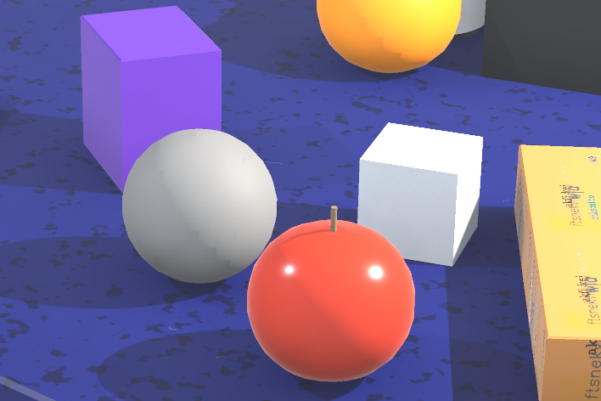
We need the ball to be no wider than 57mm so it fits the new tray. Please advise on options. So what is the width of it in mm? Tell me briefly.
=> About 65mm.
